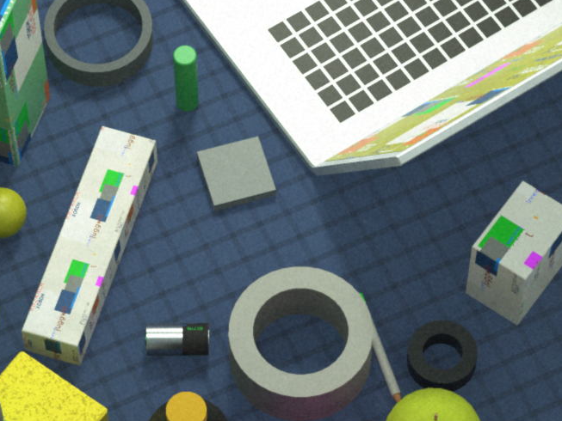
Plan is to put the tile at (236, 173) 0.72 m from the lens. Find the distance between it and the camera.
That's 2.27 m.
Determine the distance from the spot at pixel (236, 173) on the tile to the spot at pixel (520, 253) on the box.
Roughly 0.26 m in a straight line.
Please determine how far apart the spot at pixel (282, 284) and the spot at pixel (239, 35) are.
That's roughly 0.26 m.
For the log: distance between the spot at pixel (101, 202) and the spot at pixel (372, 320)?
approx 0.24 m
